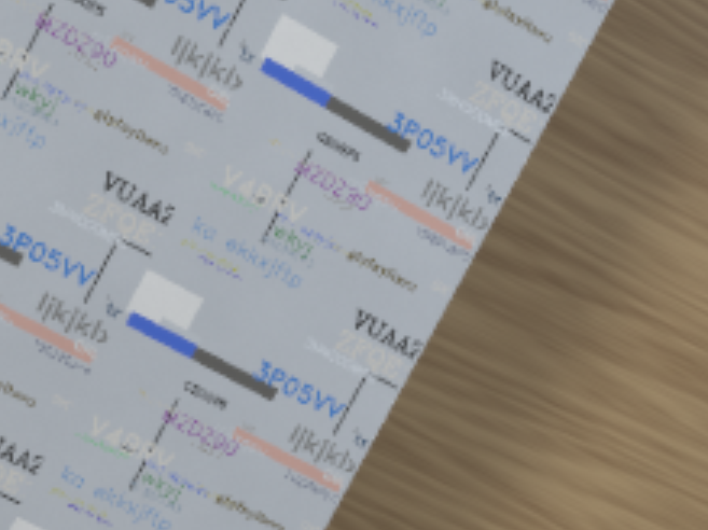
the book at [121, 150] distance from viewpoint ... 195 millimeters
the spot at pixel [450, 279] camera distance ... 202 millimeters
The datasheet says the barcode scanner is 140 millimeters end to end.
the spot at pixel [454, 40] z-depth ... 203 millimeters
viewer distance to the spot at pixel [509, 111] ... 204 millimeters
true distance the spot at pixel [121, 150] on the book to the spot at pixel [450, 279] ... 72 millimeters
